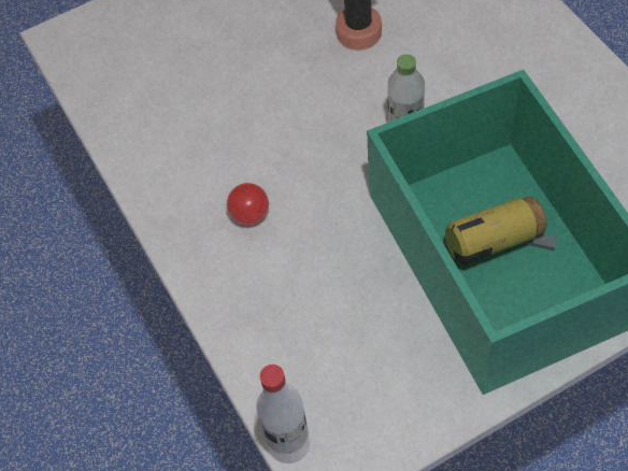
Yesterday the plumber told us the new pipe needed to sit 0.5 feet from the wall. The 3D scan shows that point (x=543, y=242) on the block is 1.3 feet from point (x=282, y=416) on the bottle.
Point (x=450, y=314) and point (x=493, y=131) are 0.8 feet apart.
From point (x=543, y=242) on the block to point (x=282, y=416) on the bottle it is 1.3 feet.
